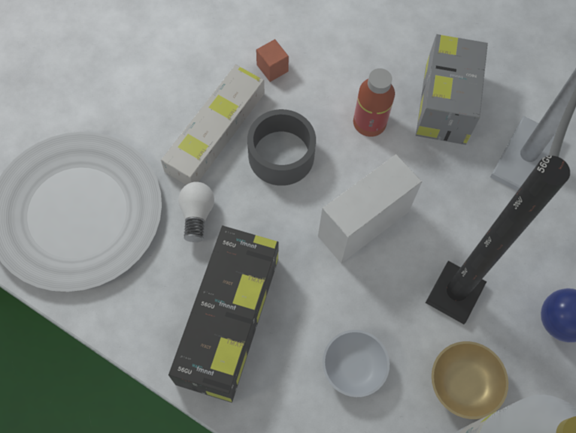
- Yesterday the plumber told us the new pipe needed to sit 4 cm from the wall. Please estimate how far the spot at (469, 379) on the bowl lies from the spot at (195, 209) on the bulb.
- 40 cm
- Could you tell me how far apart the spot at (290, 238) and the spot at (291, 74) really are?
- 26 cm
